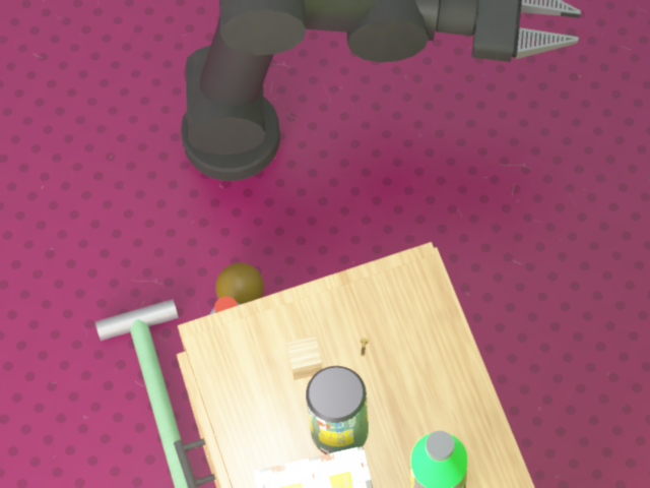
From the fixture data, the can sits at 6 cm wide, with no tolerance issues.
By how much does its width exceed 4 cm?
That comes to 2 cm.
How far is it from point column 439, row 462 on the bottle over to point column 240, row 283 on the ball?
Straight line: 64 cm.
